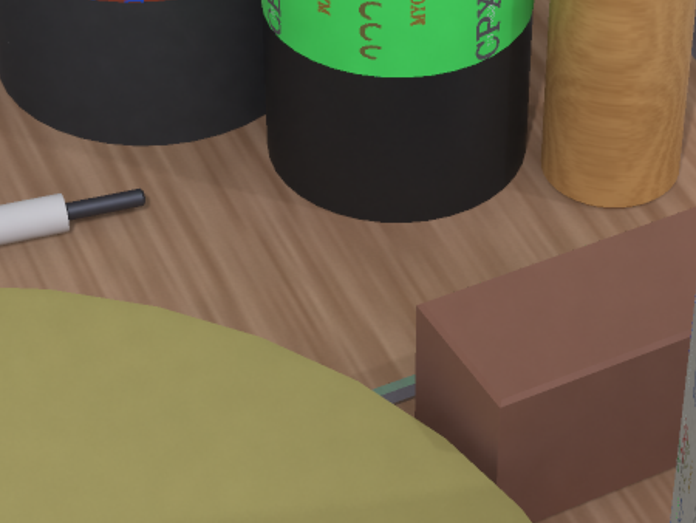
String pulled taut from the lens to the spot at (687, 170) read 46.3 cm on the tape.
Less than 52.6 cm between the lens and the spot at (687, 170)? yes
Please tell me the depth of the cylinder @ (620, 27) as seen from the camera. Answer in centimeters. about 42.8 cm
